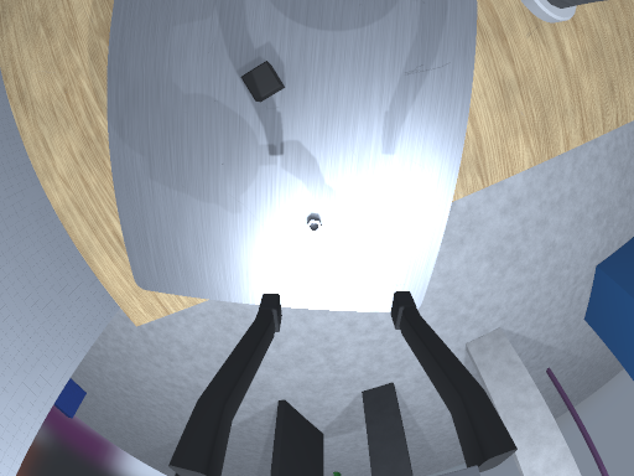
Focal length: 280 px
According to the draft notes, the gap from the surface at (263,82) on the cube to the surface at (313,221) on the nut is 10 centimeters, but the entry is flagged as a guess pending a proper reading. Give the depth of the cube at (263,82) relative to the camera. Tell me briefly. About 18.8 centimeters.
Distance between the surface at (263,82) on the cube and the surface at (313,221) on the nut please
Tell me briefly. Straight line: 13 centimeters.
